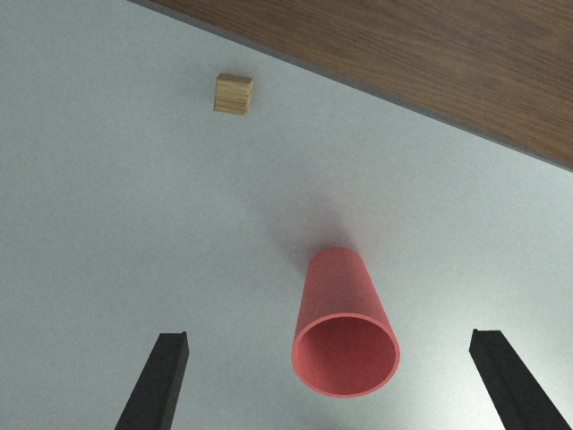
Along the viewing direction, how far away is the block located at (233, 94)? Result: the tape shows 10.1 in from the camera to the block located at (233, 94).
10.1 in
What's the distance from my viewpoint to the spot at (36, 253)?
about 12.7 in
